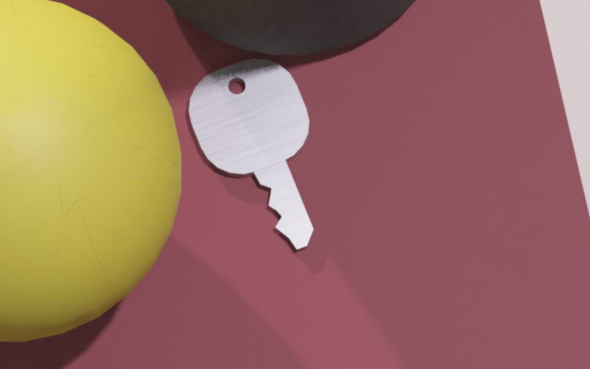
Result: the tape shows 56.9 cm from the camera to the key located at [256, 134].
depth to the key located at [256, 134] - 56.9 cm
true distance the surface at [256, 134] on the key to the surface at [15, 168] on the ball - 8.7 cm
